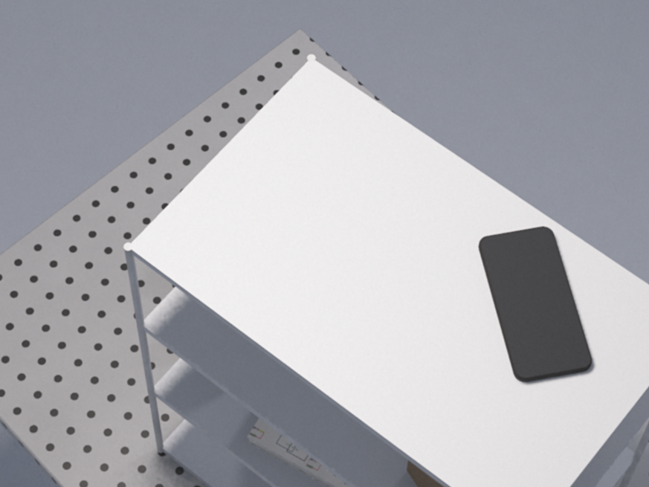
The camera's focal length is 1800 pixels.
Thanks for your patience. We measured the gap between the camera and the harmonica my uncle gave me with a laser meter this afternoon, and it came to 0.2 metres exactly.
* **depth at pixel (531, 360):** 1.64 metres
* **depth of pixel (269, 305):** 1.66 metres
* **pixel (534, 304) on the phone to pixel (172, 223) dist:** 0.35 metres
